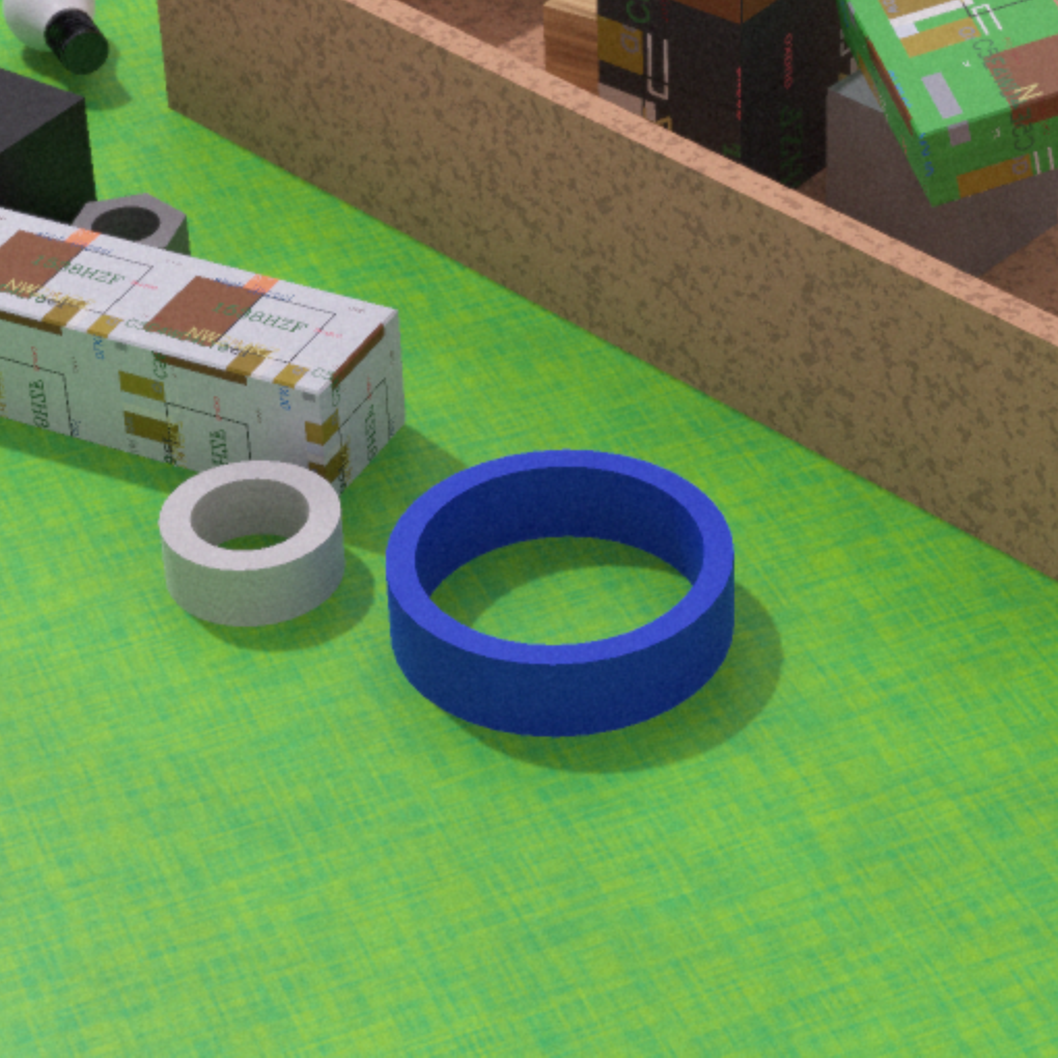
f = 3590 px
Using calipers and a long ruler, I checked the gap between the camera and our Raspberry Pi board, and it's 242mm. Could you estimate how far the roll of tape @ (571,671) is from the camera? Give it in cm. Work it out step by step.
Physical size ≈ 8.9 cm
Edge pixels: (388, 593), (733, 593)
Size in pixels = 733 − 388 = 345 px
Depth = focal length × physical size ÷ size in pixels = 3590 × 8.9 ÷ 345 = 92.6 cm
